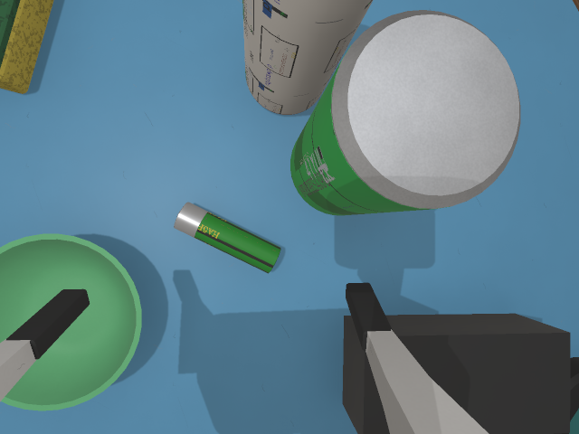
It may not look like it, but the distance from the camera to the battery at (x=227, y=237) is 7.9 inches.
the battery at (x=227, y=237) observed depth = 7.9 inches
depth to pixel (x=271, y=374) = 8.7 inches
